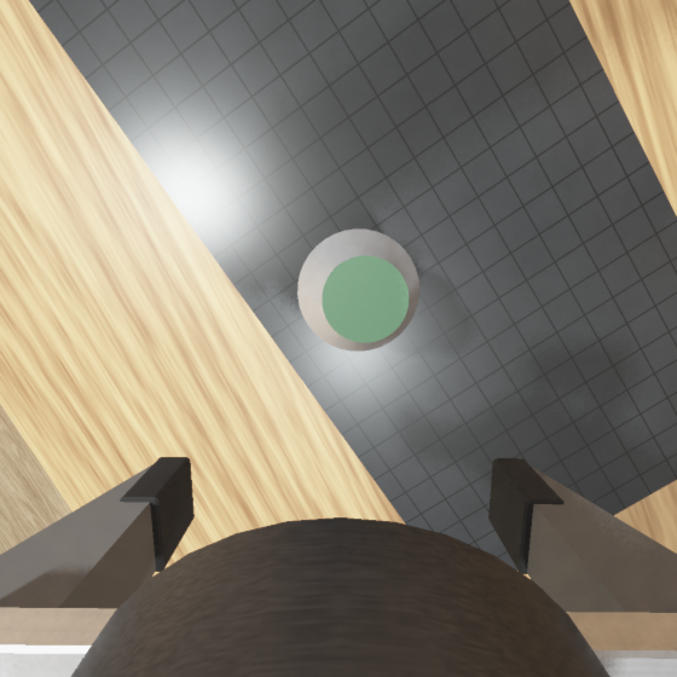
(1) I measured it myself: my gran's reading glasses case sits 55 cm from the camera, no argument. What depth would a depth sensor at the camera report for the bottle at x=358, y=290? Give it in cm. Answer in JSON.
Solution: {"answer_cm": 13.7}
